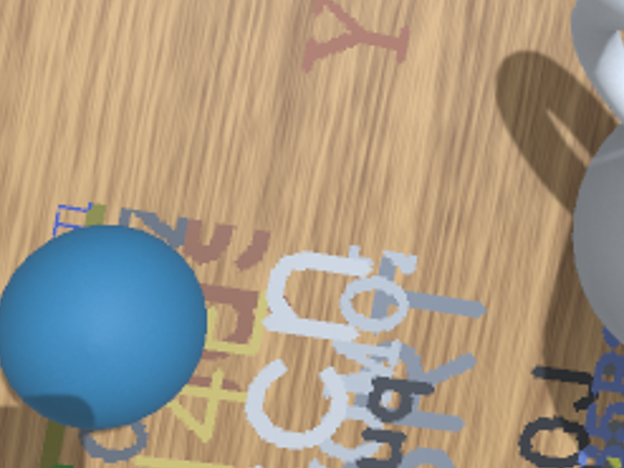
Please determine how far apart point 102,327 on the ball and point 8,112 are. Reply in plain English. Roughly 5.9 cm.
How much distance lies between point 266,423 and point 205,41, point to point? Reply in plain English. My estimate is 8.6 cm.
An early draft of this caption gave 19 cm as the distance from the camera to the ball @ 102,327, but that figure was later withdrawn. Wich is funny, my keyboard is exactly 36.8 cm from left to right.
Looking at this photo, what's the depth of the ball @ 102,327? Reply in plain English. Roughly 19.3 cm from the viewpoint.
